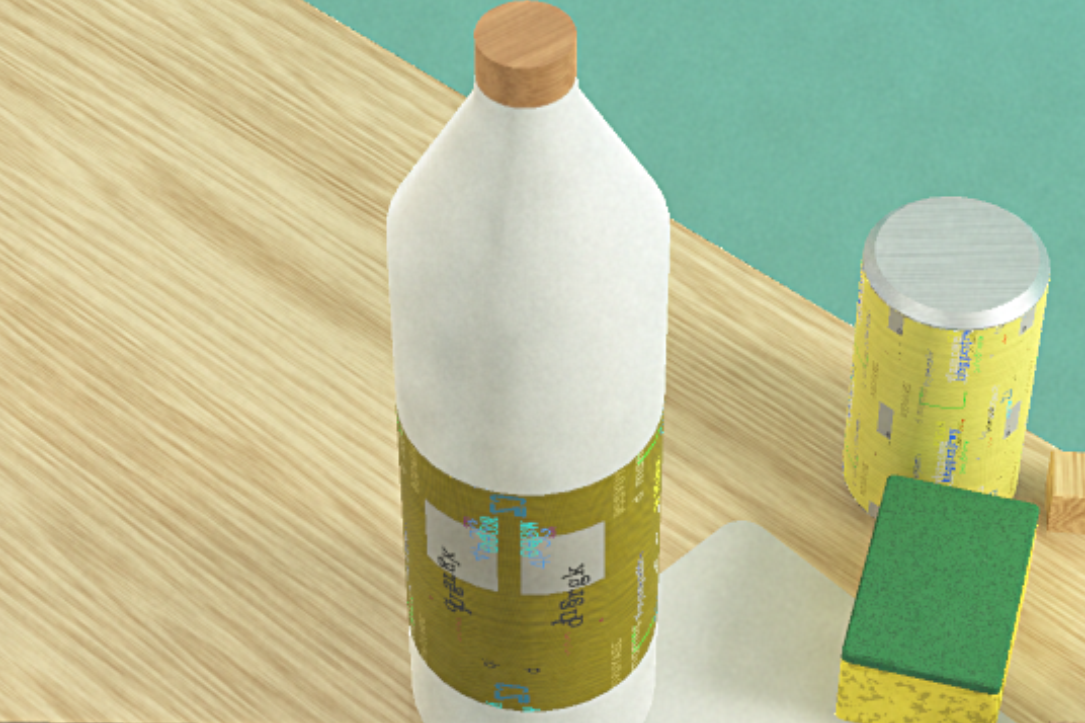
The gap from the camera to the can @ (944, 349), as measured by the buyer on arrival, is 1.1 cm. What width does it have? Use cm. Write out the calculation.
1.1 cm can't be right, so I'll go by the picture.
Distance: about 110.7 cm
Opposite edges: (853, 351), (1032, 368)
Apparent size = sqrt((1032 - 853)^2 + (368 - 351)^2) = 180 px
Focal length: about 3090 px
Real size = distance * apparent size / focal length = 110.7 * 180 / 3090 = 6.4 cm
